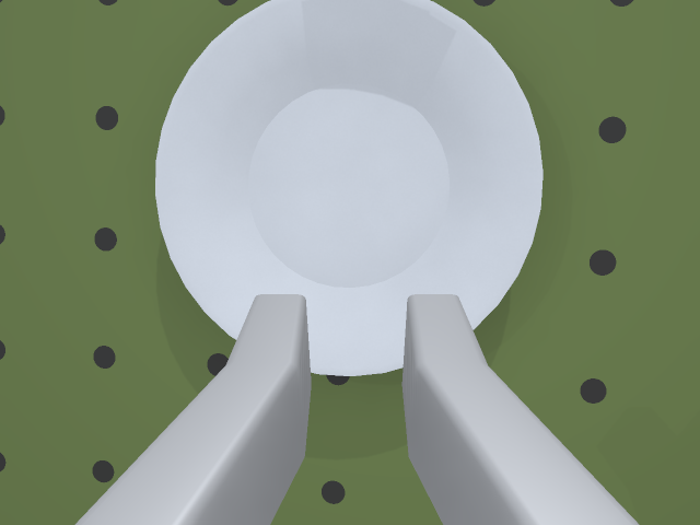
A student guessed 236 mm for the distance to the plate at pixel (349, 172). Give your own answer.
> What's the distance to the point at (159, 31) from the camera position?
About 240 mm.
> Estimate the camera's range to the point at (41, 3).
244 mm or so.
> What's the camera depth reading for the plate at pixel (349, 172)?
It's 231 mm away.
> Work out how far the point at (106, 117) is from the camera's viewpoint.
Around 244 mm.
